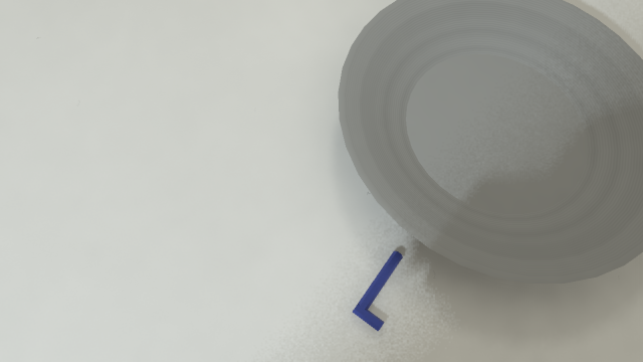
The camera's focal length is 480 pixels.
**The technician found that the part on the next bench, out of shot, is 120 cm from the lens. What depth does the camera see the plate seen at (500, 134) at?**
around 24.2 cm

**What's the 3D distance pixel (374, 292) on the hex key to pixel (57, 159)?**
around 15.6 cm

